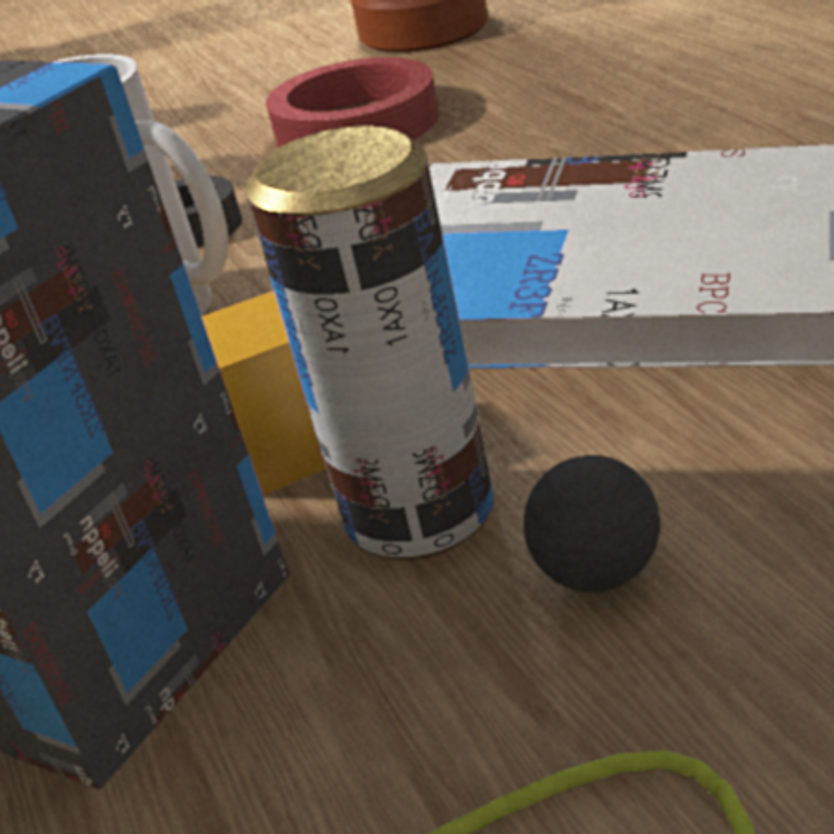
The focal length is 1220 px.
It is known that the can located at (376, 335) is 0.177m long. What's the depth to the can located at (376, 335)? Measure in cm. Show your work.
Physical size = 17.7 cm (given)
Edge pixels: (323, 131), (443, 549)
Size in the image = √((443 − 323)² + (549 − 131)²) = 435 px
Distance from the camera = focal length × physical size / size in the image = 1220 × 17.7 / 435 = 49.6 cm
